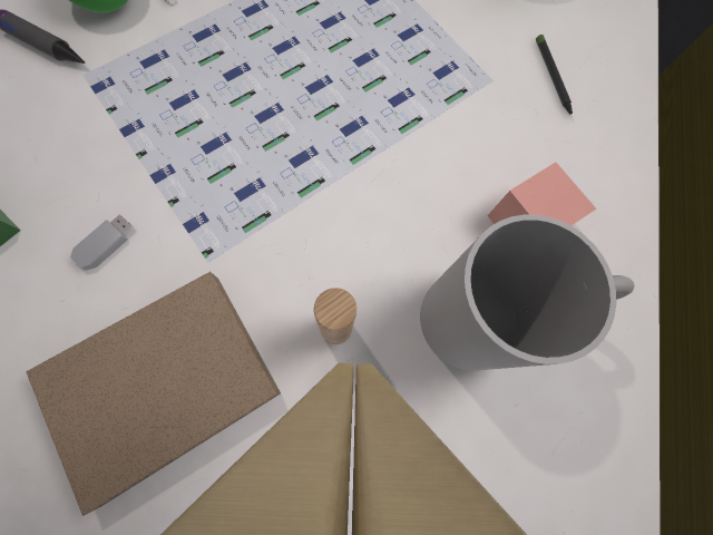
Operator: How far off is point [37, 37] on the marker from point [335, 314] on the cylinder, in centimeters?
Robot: Around 35.8 cm, point to point.
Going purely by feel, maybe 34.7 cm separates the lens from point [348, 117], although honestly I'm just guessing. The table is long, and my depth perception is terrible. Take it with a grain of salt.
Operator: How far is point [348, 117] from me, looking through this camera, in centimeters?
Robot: Estimated at 33.9 cm.
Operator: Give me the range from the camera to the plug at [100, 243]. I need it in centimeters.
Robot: Its depth is about 28.9 cm.
